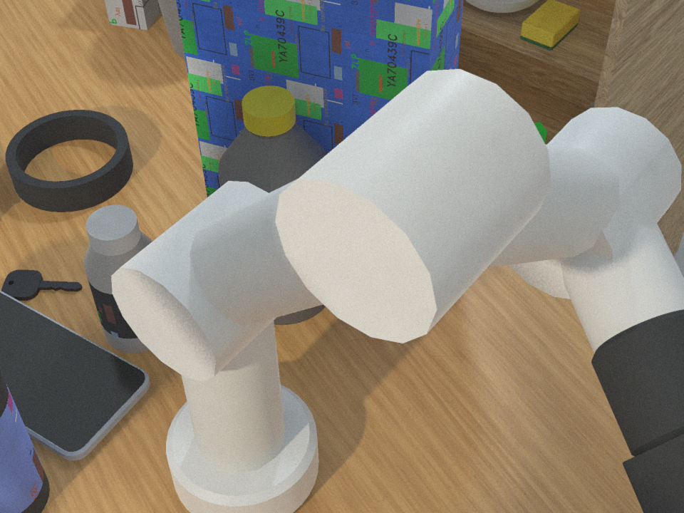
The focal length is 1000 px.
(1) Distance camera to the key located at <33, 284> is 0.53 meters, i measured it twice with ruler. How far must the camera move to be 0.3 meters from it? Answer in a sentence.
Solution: That comes to 0.23 meters.
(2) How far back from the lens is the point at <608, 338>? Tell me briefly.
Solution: Depth: 0.34 meters.
